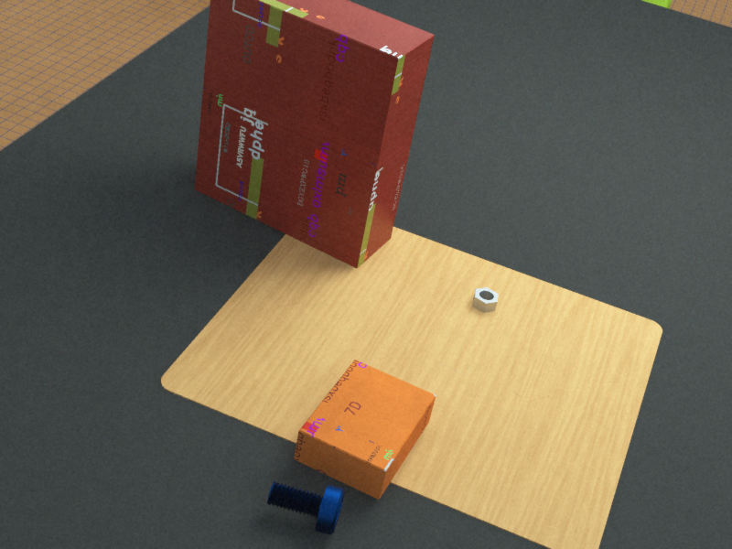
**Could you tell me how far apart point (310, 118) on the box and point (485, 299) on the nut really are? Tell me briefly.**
Close to 20.7 cm.

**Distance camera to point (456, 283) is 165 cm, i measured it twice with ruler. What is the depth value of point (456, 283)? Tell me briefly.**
165 cm, going by the figure you gave.

